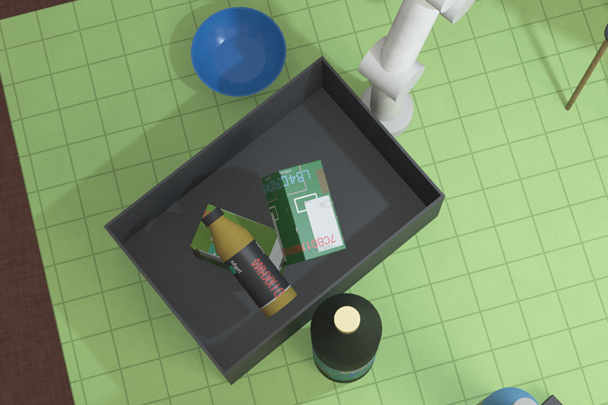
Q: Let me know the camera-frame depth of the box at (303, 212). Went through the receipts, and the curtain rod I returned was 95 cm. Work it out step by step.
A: Physical size ≈ 8.8 cm
Opposite edges: (273, 221), (333, 203)
Apparent size = sqrt((333 - 273)^2 + (221 - 203)^2) = 63 px
Focal length ≈ 1250 px
Distance = focal length * physical size / apparent size = 1250 * 8.8 / 63 = 174.6 cm
